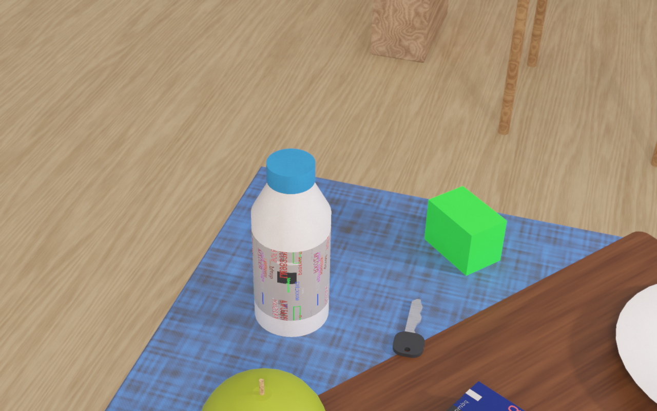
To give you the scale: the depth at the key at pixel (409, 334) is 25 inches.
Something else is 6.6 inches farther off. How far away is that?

31.6 inches

